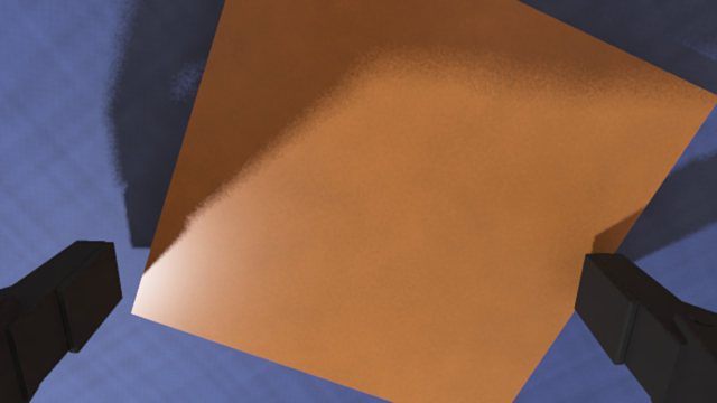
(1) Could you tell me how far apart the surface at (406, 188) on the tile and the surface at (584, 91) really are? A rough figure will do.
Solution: Approximately 4 centimeters.
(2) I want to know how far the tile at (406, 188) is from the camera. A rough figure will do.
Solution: It's about 12 centimeters away.
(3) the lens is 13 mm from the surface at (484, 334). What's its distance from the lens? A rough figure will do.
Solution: About 13 centimeters, going by the photo. Is 13 mm a typo?
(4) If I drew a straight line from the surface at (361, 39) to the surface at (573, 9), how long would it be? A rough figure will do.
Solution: About 5 centimeters apart.
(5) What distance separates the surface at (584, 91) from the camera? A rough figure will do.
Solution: It's about 11 centimeters away.
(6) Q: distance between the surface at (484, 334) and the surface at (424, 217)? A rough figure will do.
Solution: It comes to 4 centimeters.
